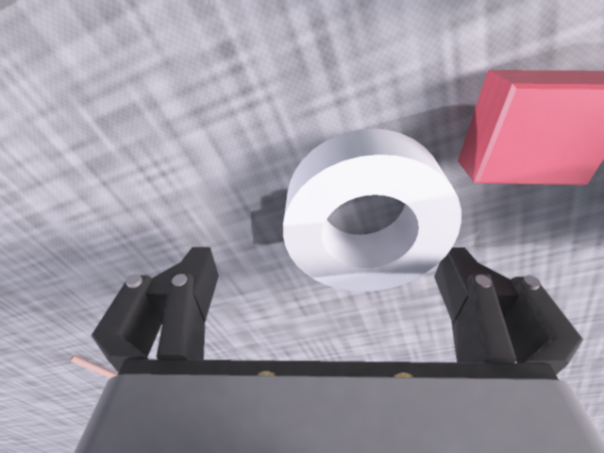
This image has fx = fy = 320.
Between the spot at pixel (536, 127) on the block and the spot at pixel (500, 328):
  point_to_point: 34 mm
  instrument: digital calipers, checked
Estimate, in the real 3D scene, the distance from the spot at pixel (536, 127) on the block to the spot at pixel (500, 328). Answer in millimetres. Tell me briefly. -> The answer is 34 mm.
